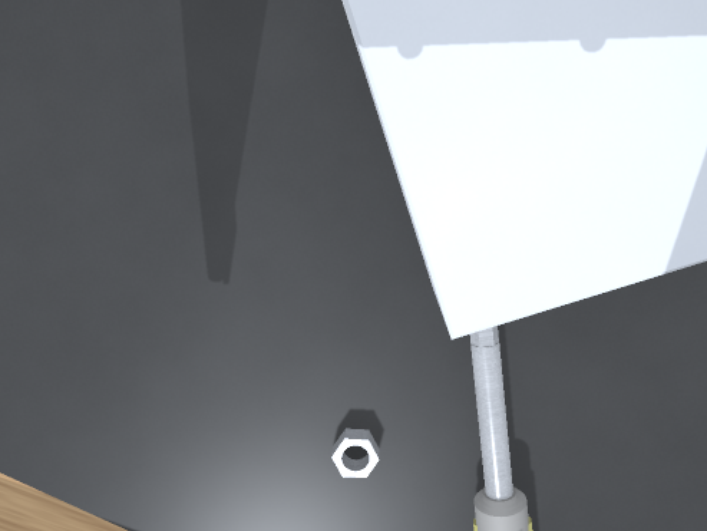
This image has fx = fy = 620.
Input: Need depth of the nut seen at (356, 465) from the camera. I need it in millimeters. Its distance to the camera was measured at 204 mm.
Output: 204 mm
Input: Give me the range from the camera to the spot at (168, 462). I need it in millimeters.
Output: 210 mm
